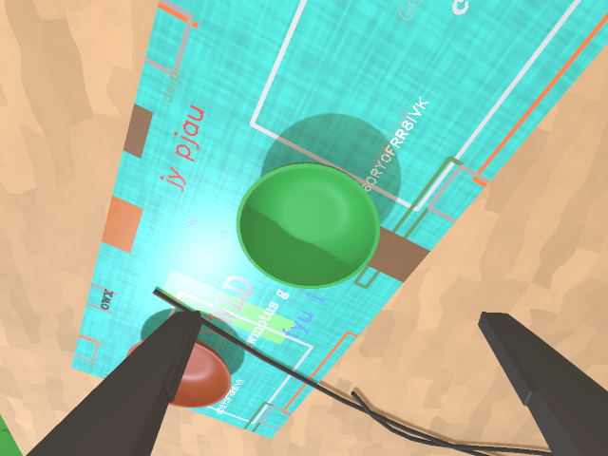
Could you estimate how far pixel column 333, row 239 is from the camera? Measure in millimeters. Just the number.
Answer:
297
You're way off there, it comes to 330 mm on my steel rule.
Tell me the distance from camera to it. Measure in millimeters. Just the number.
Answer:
330
